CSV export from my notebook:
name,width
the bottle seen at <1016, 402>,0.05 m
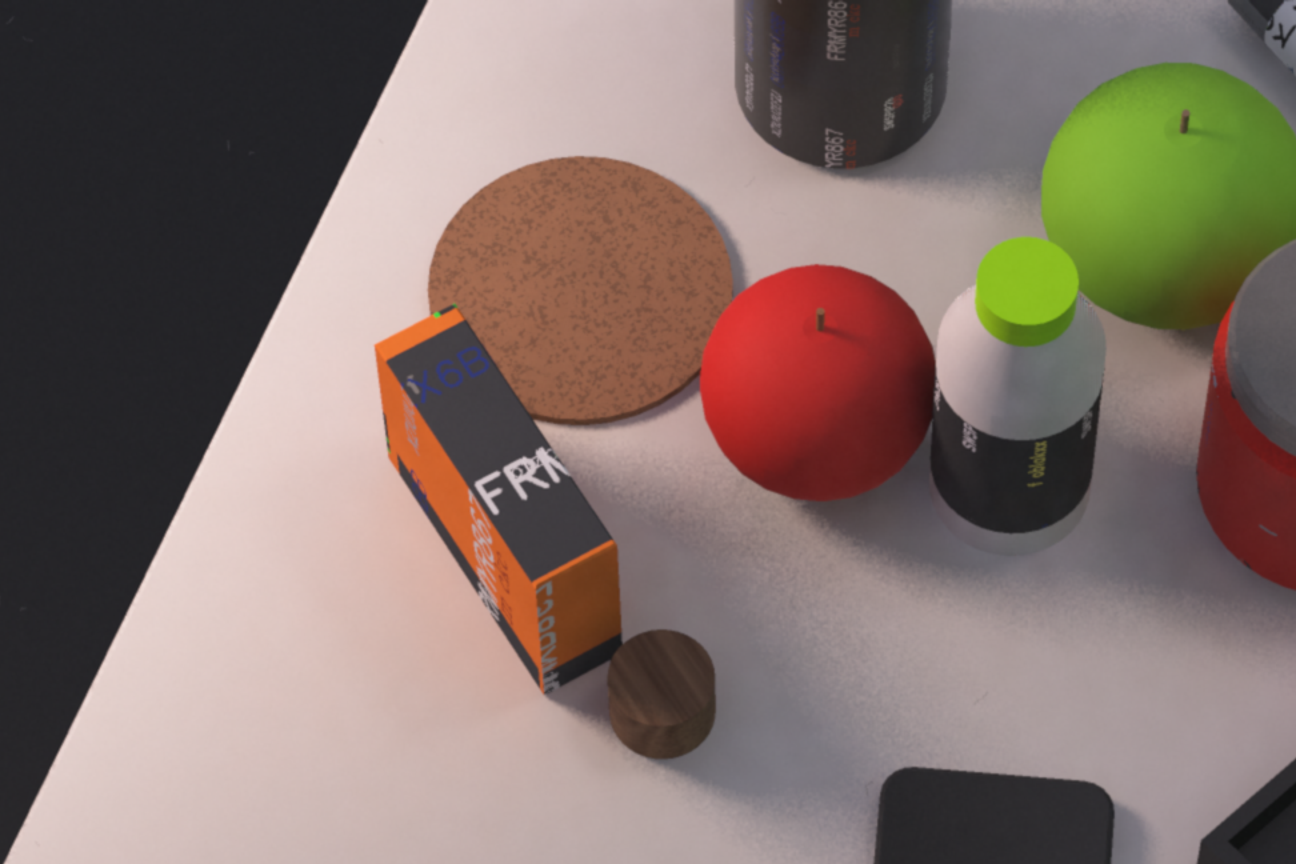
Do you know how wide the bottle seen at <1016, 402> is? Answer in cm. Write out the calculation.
Actual span = 5.0 cm, as given
There's nothing to calculate: the width is 5.0 cm.
